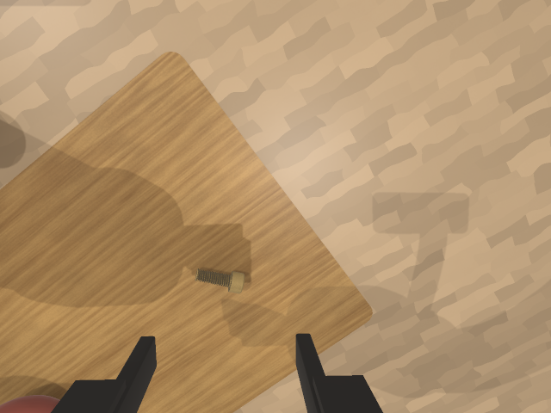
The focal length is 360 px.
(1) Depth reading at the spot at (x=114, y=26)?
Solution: 7 in.
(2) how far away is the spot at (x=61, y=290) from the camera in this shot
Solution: 8 in.
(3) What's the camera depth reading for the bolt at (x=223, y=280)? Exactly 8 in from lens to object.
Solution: 8 in.
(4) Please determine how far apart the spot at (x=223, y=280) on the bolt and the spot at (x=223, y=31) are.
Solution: 5 in.
